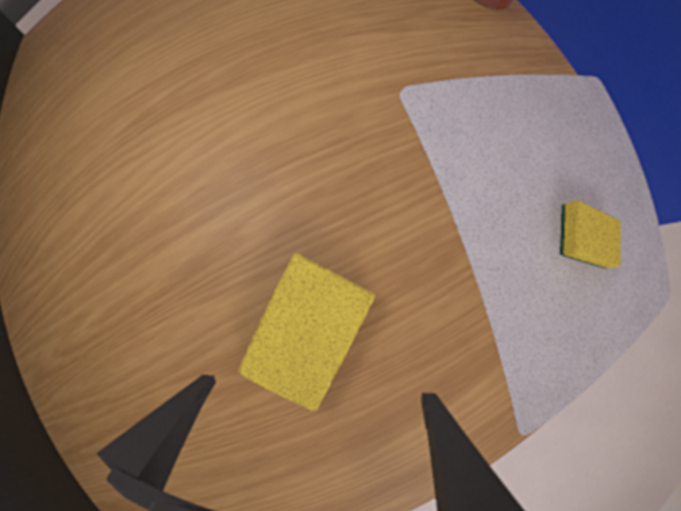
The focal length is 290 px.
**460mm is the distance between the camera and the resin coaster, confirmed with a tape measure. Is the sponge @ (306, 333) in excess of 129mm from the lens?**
Yes

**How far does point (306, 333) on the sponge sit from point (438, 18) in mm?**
About 383mm apart.

